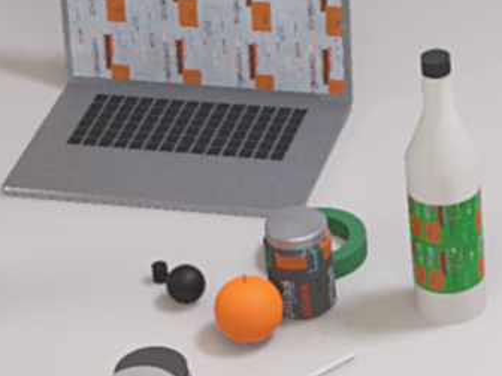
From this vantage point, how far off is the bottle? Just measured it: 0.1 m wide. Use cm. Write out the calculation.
True size = 10.0 cm (given)
Endpoints: (406, 189), (481, 185)
Size in pixels = sqrt((481 - 406)**2 + (189 - 185)**2) = 75 px
Focal length ~ 2670 px
Distance = focal length * true size / size in pixels = 2670 * 10.0 / 75 = 356.0 cm
